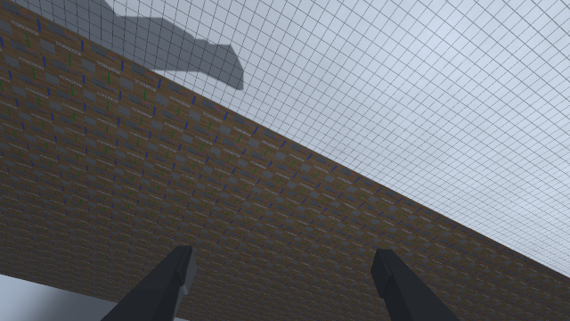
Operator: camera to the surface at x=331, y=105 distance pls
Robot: 26 cm
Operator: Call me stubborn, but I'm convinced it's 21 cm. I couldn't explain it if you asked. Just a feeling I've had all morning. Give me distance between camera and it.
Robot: 26 cm
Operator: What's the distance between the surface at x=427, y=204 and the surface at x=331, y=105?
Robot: 22 cm
